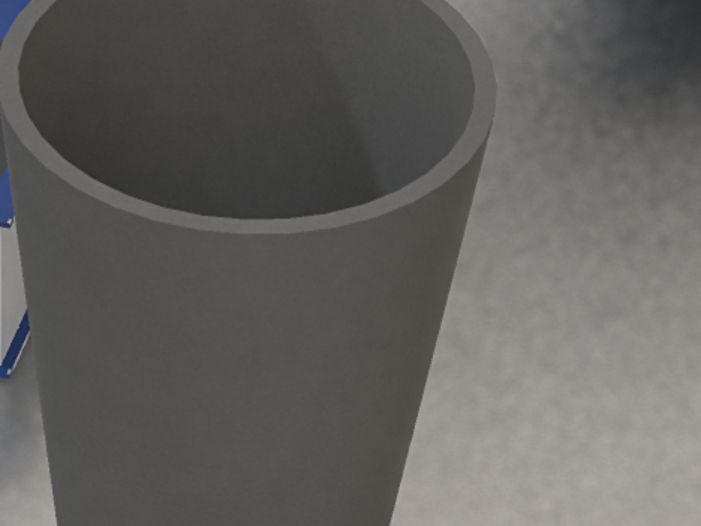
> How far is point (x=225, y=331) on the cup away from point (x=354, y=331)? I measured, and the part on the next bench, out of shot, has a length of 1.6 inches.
Estimated: 0.7 inches.
